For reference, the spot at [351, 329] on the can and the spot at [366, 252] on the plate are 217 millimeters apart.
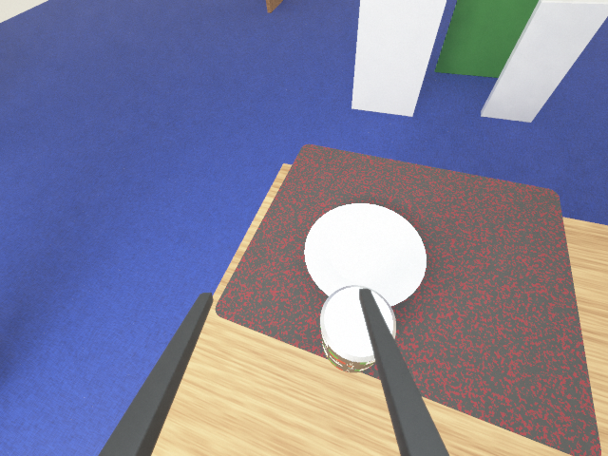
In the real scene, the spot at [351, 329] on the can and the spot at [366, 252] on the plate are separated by 217 millimeters, point to point.
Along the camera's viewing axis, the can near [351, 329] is 310 millimeters out.
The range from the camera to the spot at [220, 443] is 367 millimeters.
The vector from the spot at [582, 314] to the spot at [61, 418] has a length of 1630 millimeters.
